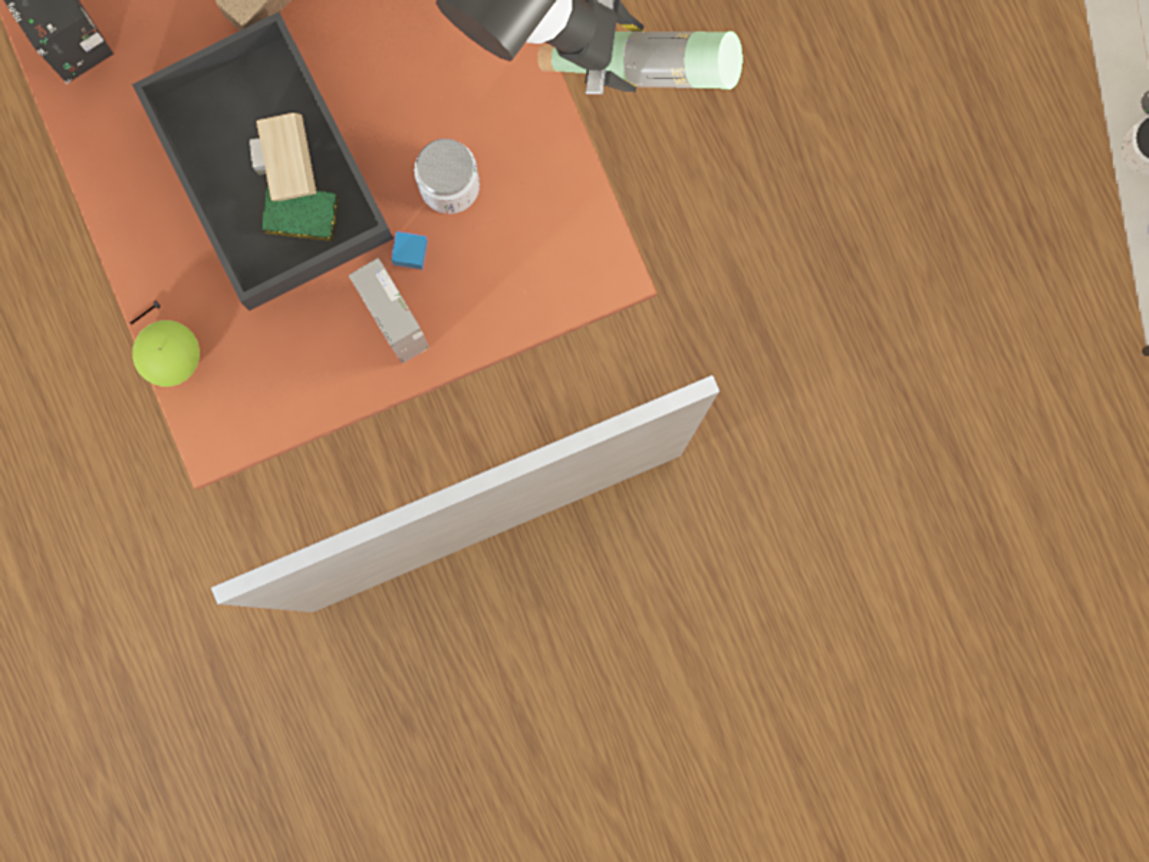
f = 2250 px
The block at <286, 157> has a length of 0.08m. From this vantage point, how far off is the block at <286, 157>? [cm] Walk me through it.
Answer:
Actual span ≈ 8.0 cm (as stated)
Edge pixels: (279, 117), (294, 198)
Span in pixels = √((294 - 279)² + (198 - 117)²) = 82 px
Depth = focal length · actual span / span in pixels = 2250 · 8.0 / 82 = 219.5 cm
